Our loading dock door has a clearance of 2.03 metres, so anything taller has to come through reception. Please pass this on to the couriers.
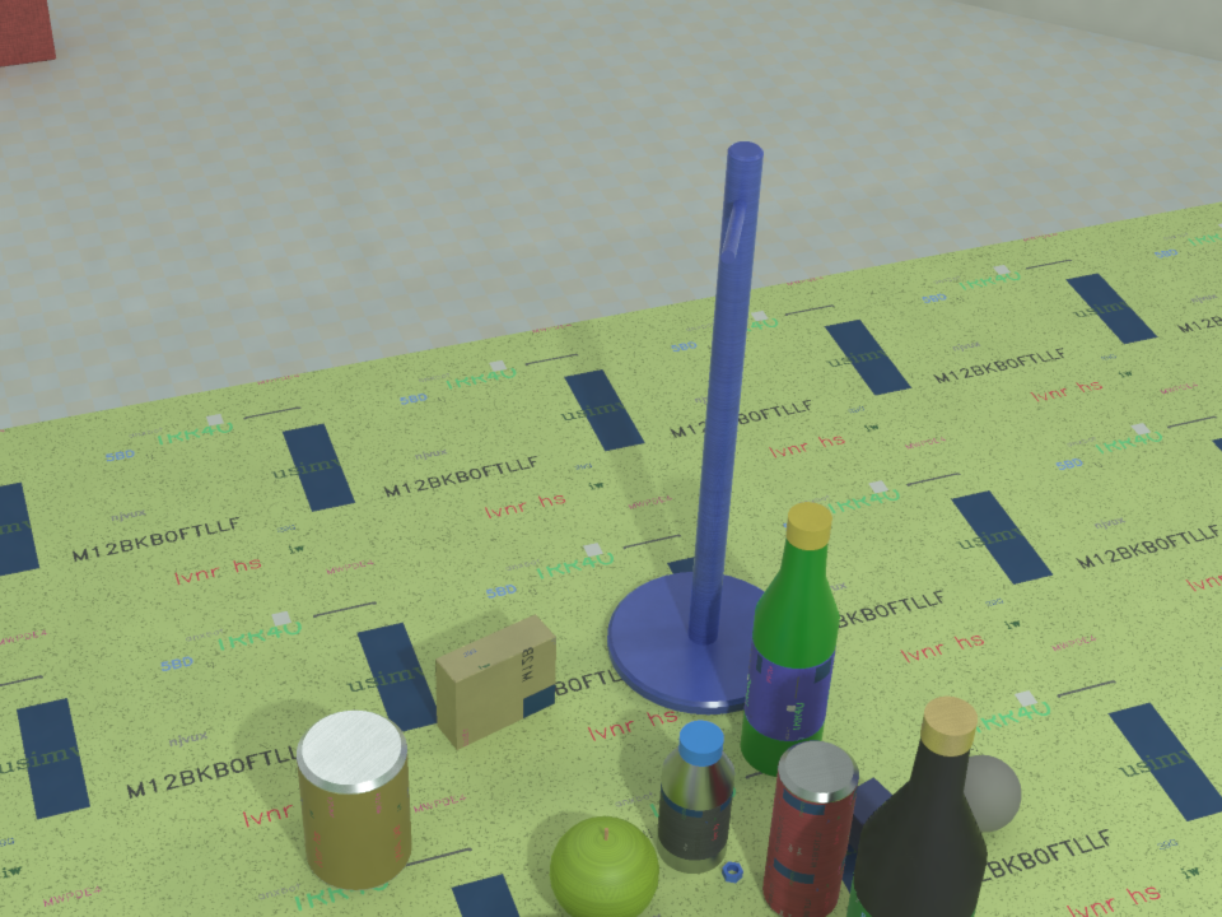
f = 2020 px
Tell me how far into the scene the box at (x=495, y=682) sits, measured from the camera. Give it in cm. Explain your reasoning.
Actual size ≈ 9.7 cm
Opposite edges: (436, 708), (556, 654)
Size in pixels = √((556 − 436)² + (708 − 654)²) = 132 px
Distance from the camera = focal length × actual size / size in pixels = 2020 × 9.7 / 132 = 148.4 cm
